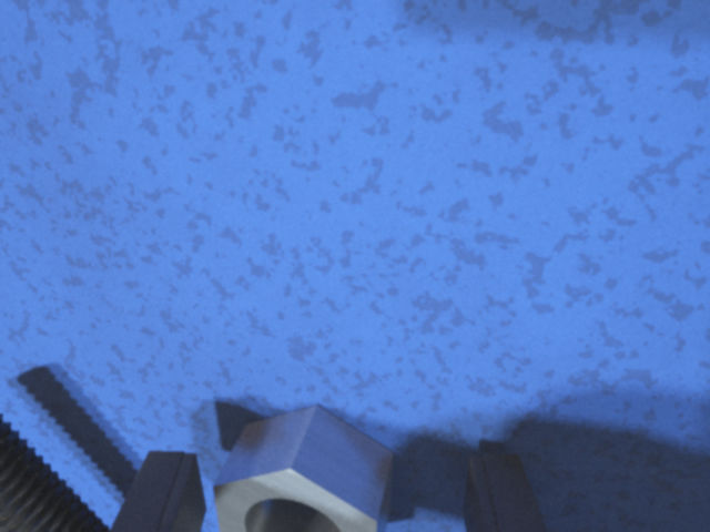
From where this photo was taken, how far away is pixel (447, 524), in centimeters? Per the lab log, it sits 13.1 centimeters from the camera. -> 13.1
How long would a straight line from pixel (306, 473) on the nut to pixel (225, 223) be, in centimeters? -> 4.7
